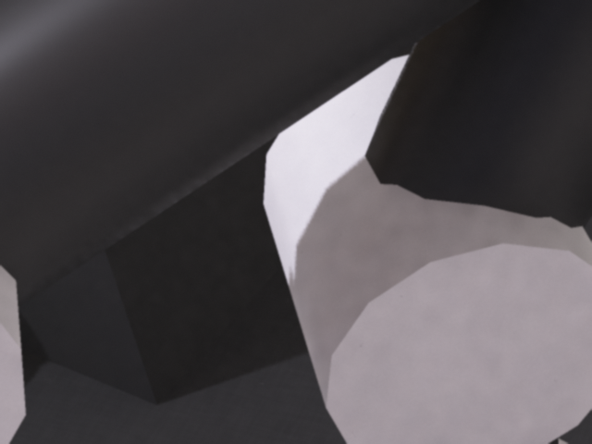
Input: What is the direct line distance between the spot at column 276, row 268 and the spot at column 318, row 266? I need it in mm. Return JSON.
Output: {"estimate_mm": 331}
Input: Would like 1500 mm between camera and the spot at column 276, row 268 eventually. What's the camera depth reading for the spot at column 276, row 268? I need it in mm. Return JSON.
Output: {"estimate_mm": 794}
